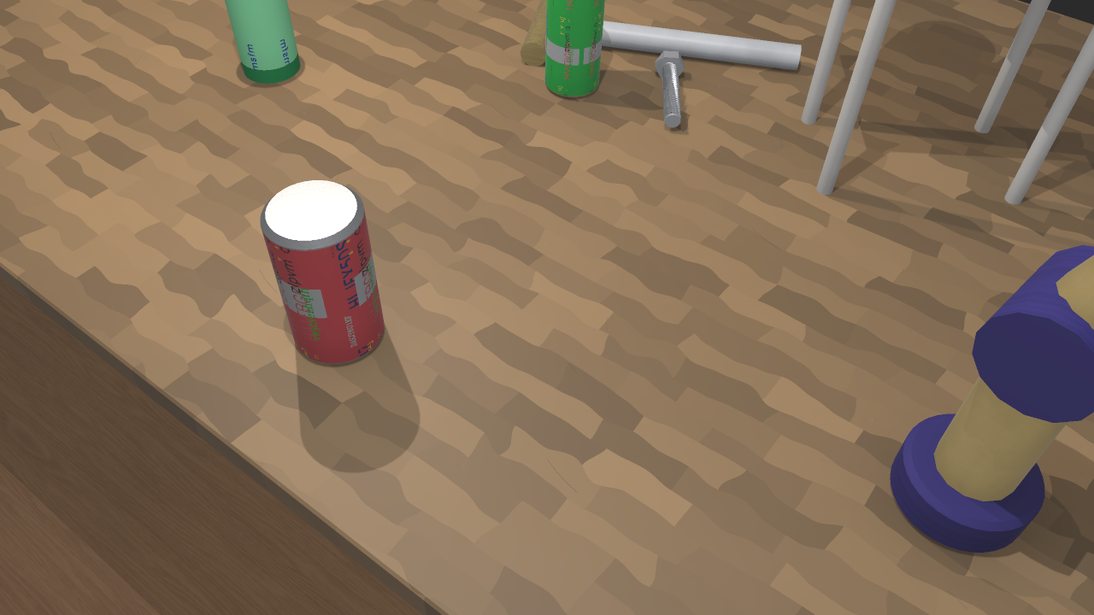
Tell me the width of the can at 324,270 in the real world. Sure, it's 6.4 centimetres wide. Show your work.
True span ≈ 6.4 cm (as stated)
So the width is 6.4 cm.
